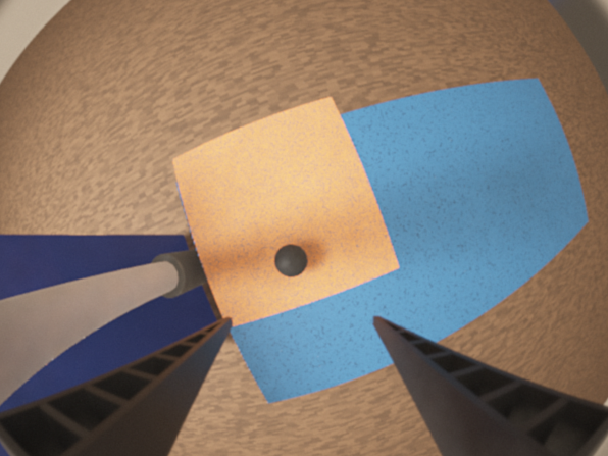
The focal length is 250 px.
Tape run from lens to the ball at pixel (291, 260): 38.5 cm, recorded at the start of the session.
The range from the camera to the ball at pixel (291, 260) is 38.5 cm.
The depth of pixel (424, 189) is 44 cm.
